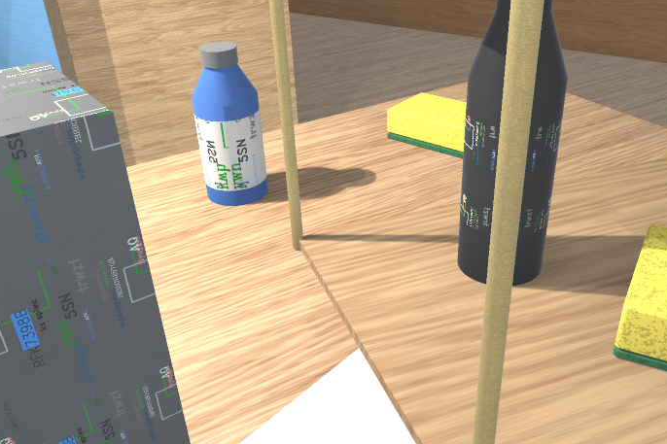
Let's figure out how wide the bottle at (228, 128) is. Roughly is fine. 5 centimetres.
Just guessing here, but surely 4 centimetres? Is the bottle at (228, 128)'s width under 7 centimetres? Yes.
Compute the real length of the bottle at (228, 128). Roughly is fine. 14 centimetres.
